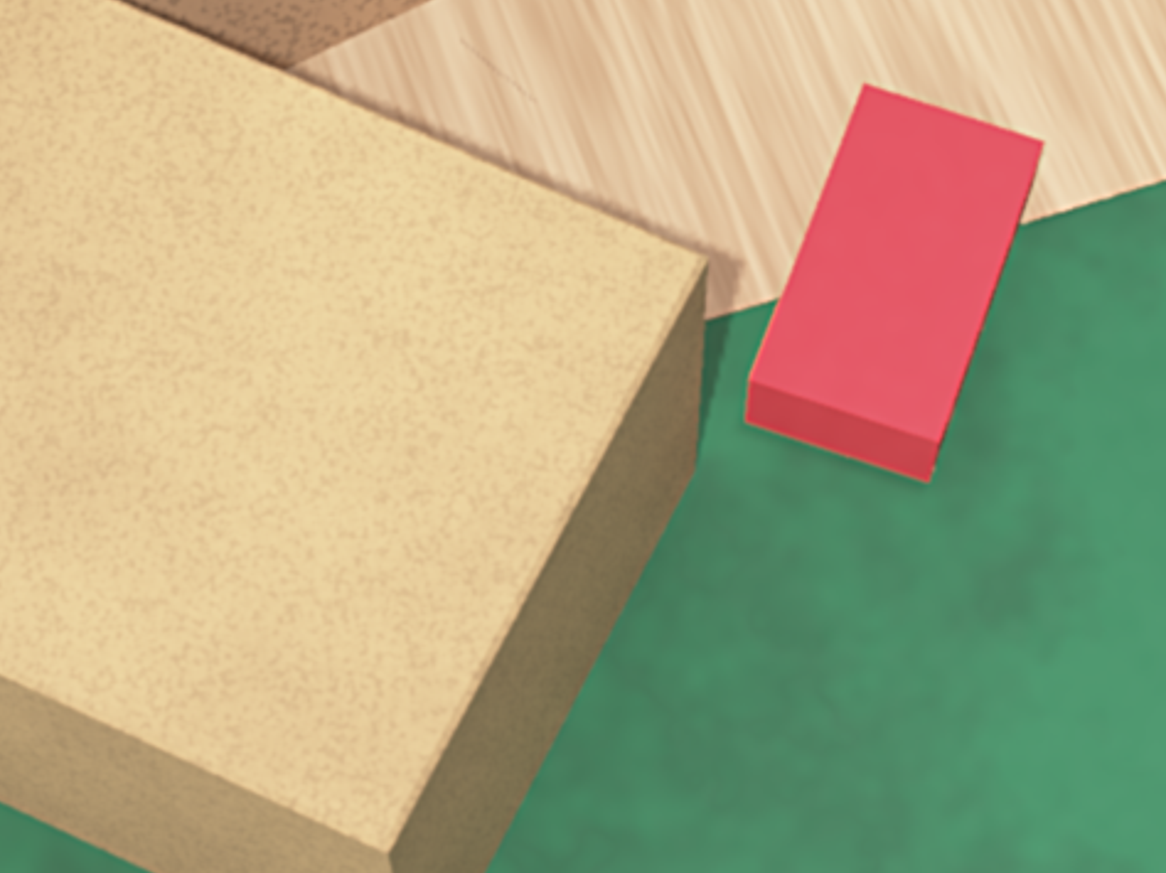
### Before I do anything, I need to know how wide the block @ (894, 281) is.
Approx. 2.6 centimetres

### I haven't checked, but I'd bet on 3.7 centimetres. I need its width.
Approx. 2.6 centimetres

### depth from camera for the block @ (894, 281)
Approx. 39.9 centimetres

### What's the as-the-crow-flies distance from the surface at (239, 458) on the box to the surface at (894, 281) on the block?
Approx. 10.2 centimetres

